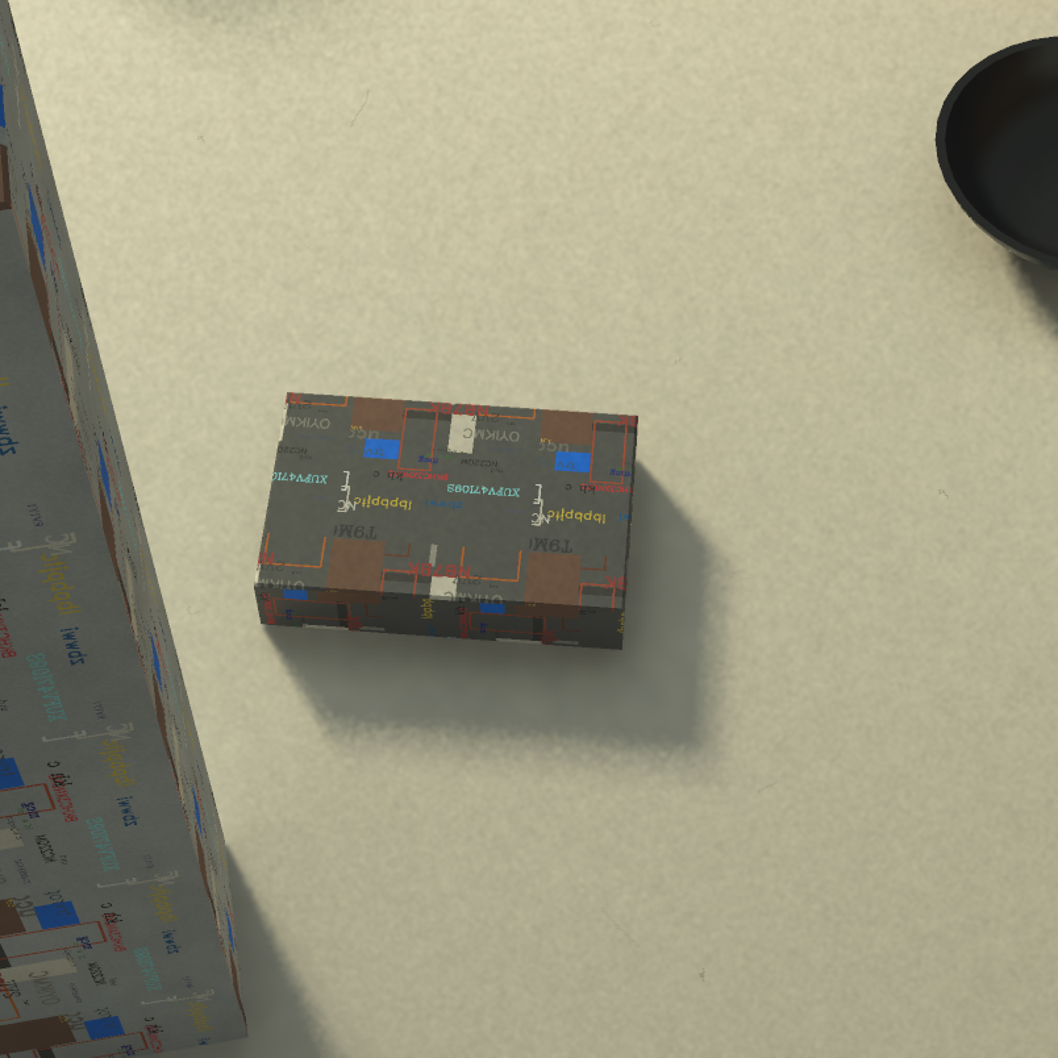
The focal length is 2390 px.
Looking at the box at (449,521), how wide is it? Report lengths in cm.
About 7 centimetres
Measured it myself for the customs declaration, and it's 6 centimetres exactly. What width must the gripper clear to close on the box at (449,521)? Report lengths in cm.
6 centimetres
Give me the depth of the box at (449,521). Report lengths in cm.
About 58 centimetres
